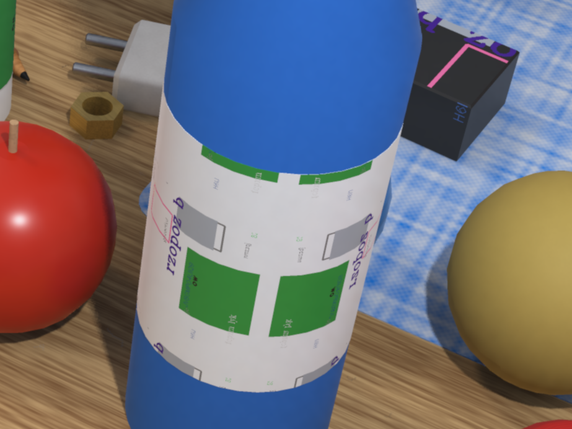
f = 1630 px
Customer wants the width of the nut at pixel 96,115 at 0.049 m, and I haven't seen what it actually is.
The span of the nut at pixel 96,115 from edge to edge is 0.018 m.
